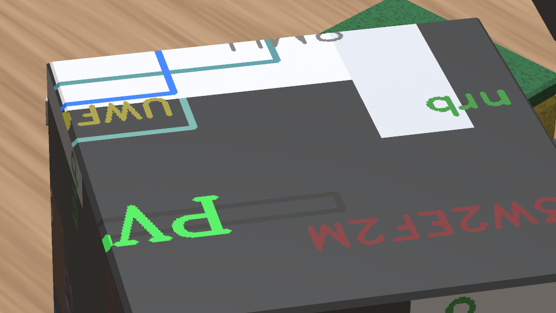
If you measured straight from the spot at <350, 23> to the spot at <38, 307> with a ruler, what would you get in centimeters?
12.9

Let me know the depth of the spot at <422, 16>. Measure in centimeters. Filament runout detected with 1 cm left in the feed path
73.8

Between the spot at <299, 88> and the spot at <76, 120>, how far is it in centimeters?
3.4

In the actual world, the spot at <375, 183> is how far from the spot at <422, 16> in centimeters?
38.6

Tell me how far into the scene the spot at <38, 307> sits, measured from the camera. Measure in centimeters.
68.2

